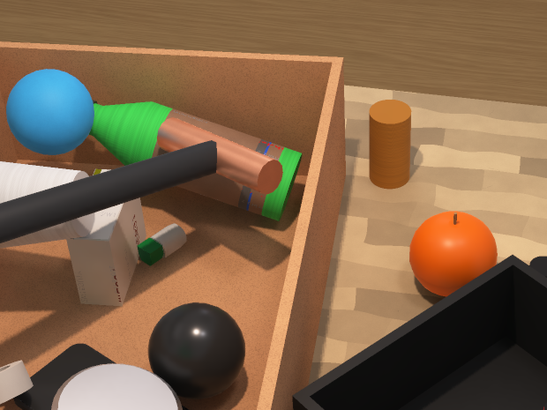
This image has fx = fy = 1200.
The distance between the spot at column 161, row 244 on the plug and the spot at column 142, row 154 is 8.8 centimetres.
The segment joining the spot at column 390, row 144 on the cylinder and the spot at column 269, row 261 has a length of 17.1 centimetres.
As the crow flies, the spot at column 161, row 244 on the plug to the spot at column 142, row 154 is 8.8 centimetres.
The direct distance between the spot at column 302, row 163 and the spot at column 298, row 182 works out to 2 centimetres.
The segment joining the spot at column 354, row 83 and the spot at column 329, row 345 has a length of 192 centimetres.
